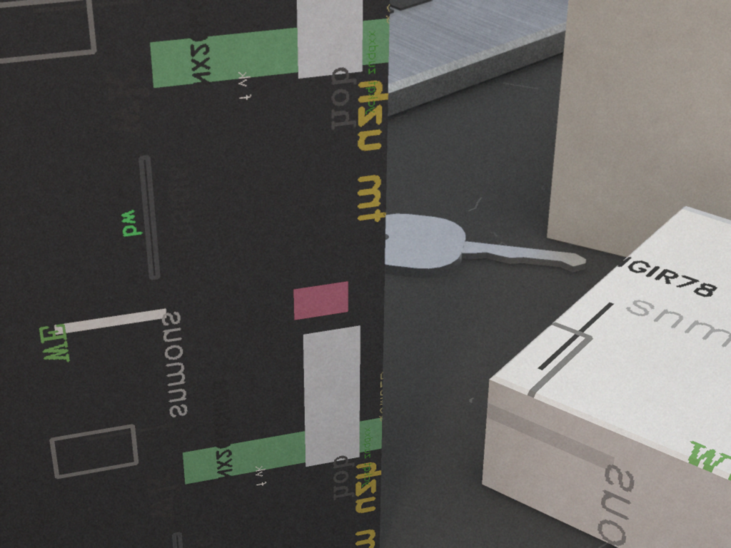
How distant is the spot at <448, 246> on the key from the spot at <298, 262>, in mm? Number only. 142
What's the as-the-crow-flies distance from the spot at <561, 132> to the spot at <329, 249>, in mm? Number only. 144
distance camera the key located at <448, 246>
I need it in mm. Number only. 364
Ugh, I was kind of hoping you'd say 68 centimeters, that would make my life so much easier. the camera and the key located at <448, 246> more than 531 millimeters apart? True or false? False
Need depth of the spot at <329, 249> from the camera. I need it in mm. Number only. 227
